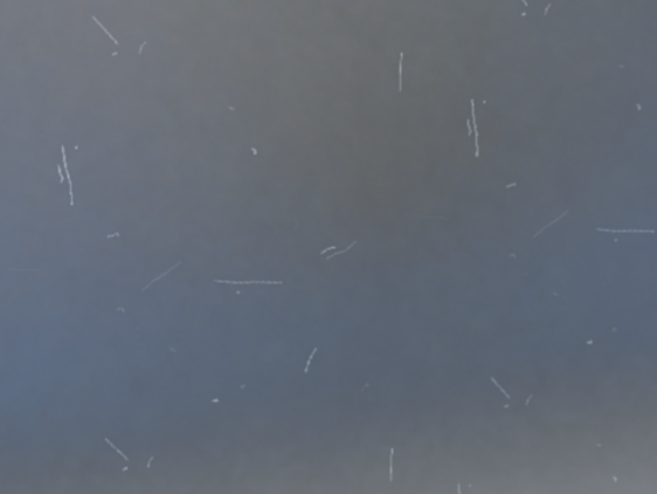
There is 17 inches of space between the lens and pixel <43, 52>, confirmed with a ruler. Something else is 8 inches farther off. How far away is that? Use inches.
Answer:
25
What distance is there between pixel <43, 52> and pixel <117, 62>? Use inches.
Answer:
0.6
